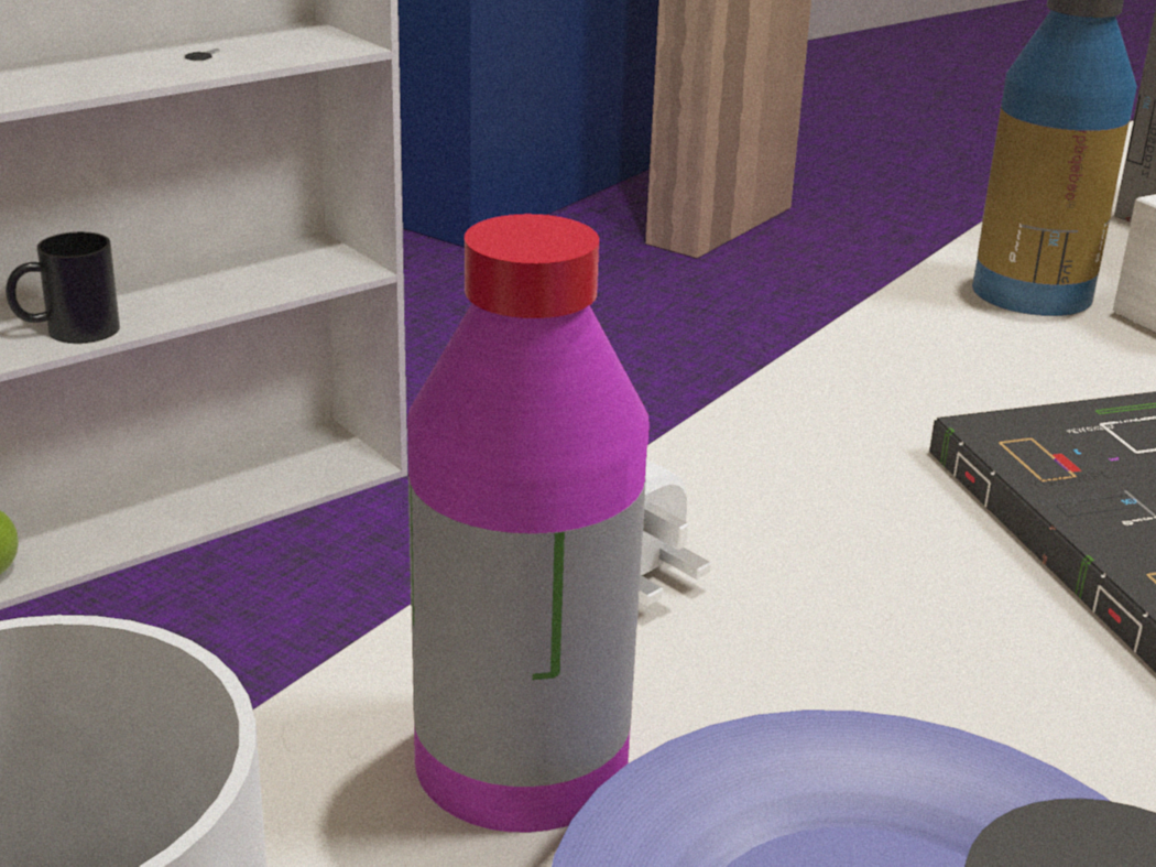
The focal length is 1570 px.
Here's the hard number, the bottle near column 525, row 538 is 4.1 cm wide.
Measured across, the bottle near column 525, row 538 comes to 4.1 cm.
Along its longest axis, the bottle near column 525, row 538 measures 11.5 cm.
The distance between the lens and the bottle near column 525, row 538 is 26.6 cm.
